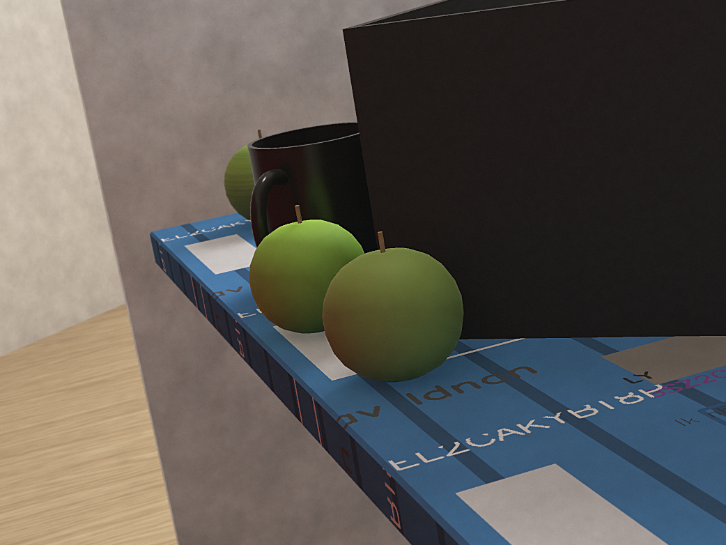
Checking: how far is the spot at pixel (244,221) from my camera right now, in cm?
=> Around 108.8 cm
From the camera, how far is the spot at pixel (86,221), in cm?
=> Around 397.9 cm
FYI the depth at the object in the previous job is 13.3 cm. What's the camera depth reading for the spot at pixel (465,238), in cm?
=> Around 66.5 cm
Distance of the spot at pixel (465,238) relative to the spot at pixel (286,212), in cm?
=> Around 17.9 cm
